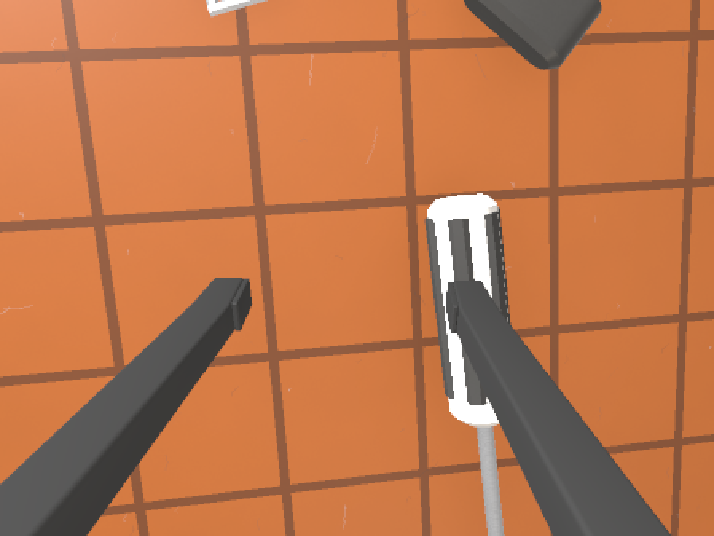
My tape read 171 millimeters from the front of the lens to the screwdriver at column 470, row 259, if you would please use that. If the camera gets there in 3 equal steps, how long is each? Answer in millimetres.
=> That comes to 57 millimeters.
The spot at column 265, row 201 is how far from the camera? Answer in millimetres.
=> Depth: 189 millimeters.
